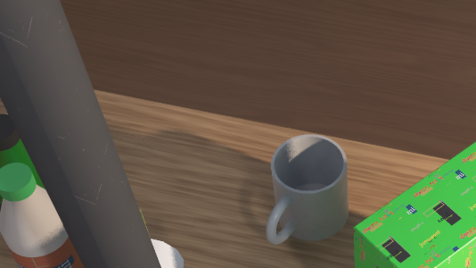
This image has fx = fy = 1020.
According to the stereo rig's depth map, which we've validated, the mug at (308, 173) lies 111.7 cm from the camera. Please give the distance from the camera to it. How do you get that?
Distance from the camera: about 111.7 cm (as stated)
No estimate is needed, so the answer is 111.7 cm.
